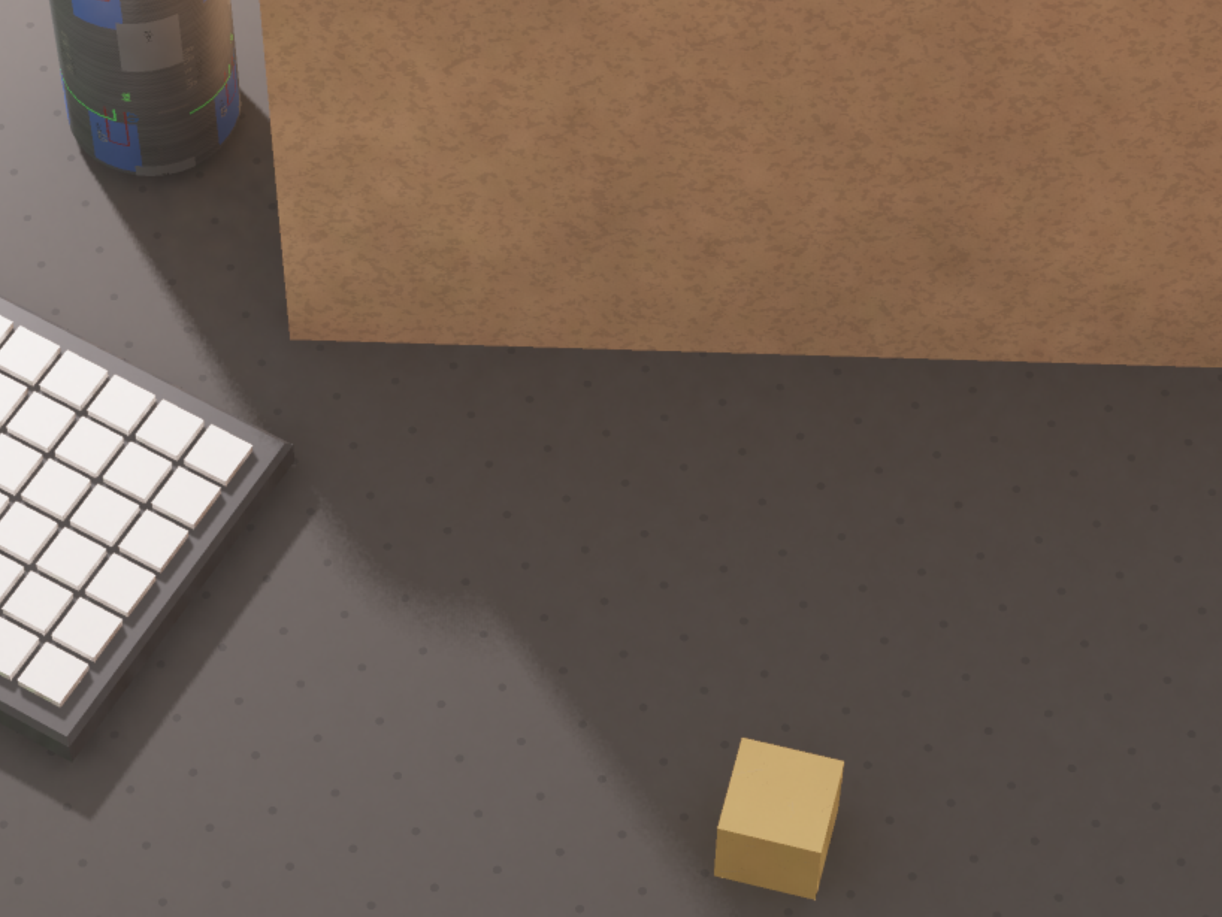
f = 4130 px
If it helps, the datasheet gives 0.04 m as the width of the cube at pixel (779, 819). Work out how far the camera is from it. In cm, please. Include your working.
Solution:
Actual span: about 4.0 cm, as given
Edge pixels: (723, 805), (830, 830)
Span in pixels = sqrt((830 - 723)^2 + (830 - 805)^2) = 110 px
Depth = focal length * actual span / span in pixels = 4130 * 4.0 / 110 = 150.2 cm
